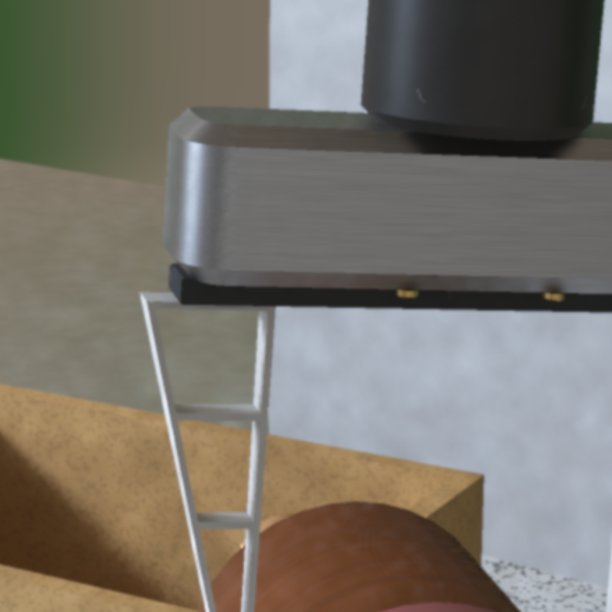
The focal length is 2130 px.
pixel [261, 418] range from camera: 47.7cm.
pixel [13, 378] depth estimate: 489.7cm.
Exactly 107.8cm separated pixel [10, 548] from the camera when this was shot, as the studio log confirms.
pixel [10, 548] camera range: 107.8cm.
